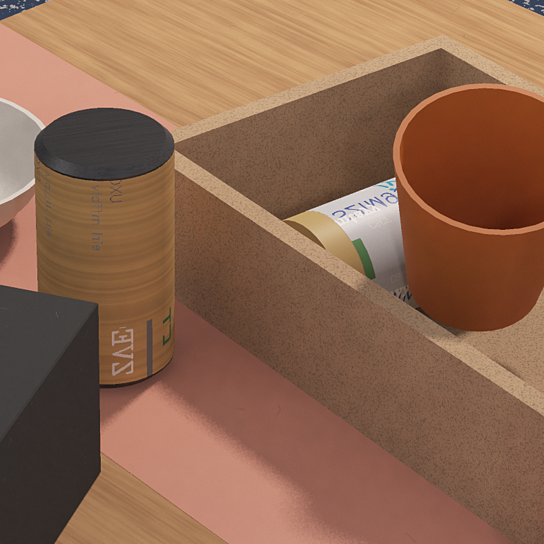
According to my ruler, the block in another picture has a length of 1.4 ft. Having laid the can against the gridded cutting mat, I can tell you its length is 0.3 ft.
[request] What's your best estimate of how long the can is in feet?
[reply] 0.3 ft
